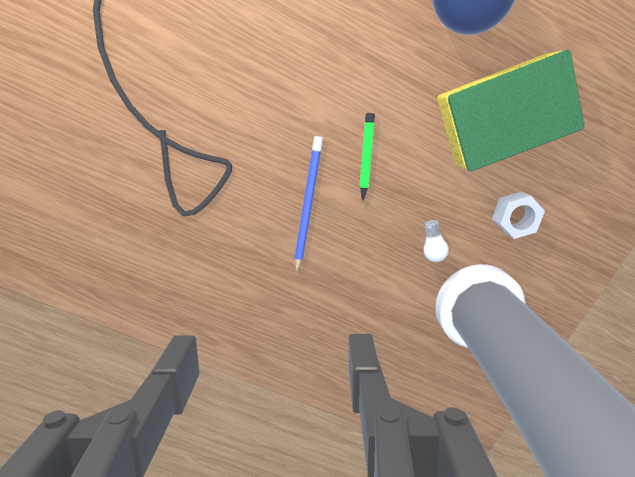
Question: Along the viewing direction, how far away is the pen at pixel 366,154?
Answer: Looks like 427 mm.

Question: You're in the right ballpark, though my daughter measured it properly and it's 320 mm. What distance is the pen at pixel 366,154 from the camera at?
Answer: I'll go with the given 320 mm.

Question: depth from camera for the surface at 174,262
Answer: It's 343 mm away.

